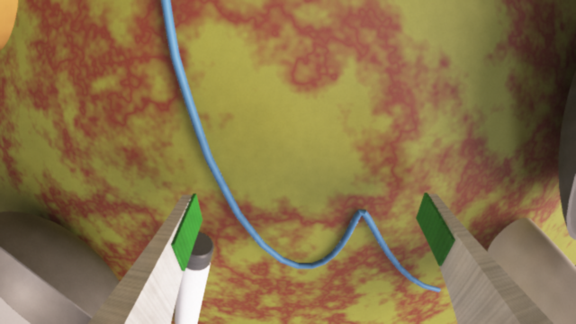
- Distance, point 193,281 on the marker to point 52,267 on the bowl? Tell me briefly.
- They're about 81 mm apart.
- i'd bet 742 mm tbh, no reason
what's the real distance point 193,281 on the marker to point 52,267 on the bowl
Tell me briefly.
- About 81 mm apart.
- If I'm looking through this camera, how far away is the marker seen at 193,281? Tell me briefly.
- Its depth is about 141 mm.
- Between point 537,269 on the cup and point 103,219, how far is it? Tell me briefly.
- Around 270 mm.
